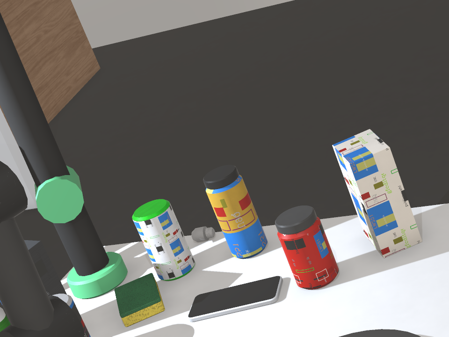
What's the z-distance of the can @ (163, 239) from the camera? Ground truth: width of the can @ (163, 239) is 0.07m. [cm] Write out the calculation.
Actual size = 7.0 cm, as given
Endpoints: (145, 248), (182, 232)
Size in pixels = √((182 - 145)² + (248 - 232)²) = 40 px
Focal length ≈ 1150 px
Distance from the camera = focal length · actual size / size in pixels = 1150 · 7.0 / 40 = 201.2 cm
